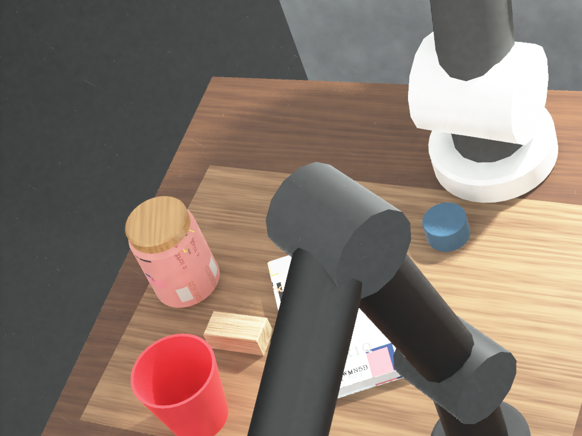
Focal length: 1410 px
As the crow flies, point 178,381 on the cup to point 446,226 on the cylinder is 12.1 inches.
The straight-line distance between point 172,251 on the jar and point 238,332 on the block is 4.1 inches.
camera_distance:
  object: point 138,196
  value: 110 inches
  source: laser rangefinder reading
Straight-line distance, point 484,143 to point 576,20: 16 inches.
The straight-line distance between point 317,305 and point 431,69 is 20.6 inches.
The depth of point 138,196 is 110 inches.
